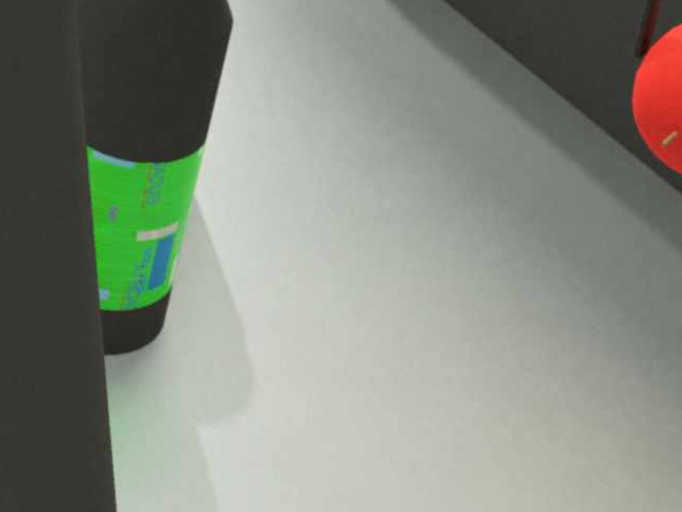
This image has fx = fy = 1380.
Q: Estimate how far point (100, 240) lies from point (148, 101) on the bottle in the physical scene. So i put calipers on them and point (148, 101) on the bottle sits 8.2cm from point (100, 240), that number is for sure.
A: That's given as 8.2cm.
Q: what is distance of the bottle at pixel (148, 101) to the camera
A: The camera is 60.4cm from the bottle at pixel (148, 101).
